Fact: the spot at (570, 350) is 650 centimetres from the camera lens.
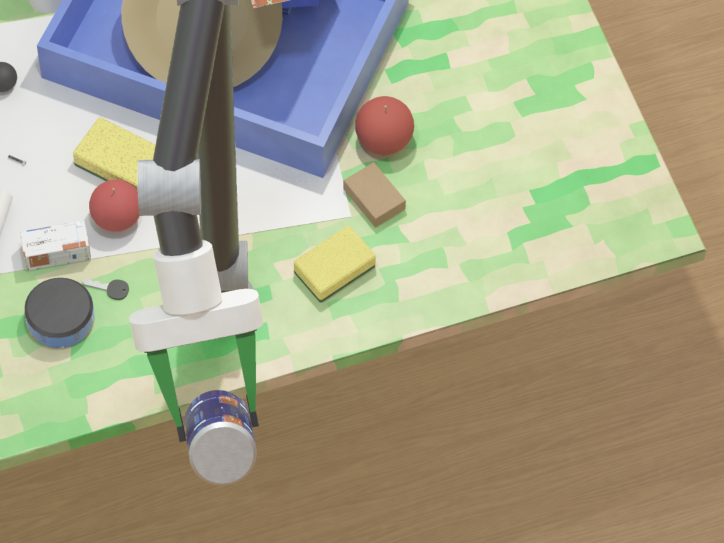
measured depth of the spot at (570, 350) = 650 centimetres
